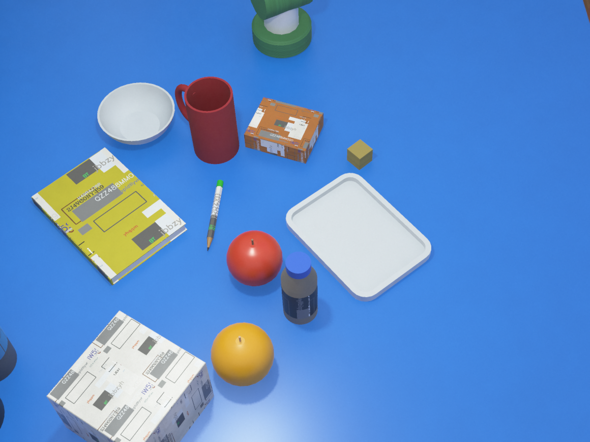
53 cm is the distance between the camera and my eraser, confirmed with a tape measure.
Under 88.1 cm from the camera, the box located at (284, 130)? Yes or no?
No
